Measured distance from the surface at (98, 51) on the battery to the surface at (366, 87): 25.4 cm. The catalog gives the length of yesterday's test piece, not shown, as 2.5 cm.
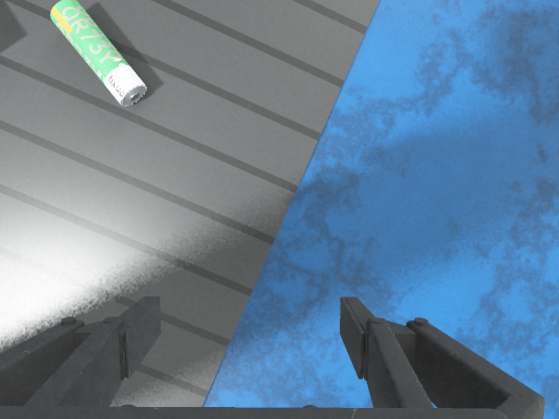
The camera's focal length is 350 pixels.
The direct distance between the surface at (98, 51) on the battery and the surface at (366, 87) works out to 25.4 cm.
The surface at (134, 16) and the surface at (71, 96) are 9.8 cm apart.
